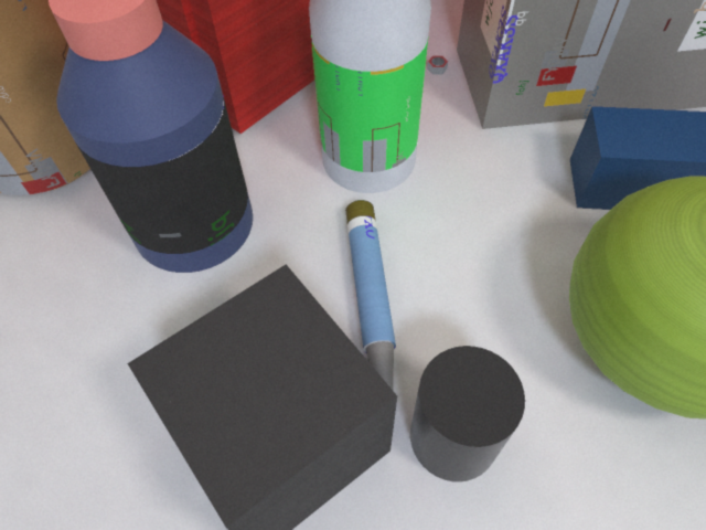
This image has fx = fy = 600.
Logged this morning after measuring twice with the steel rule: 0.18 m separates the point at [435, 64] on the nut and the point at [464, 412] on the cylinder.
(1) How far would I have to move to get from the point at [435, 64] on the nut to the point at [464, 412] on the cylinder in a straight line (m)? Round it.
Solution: 0.18 m.
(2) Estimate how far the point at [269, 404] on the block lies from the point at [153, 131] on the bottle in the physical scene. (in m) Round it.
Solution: 0.08 m.
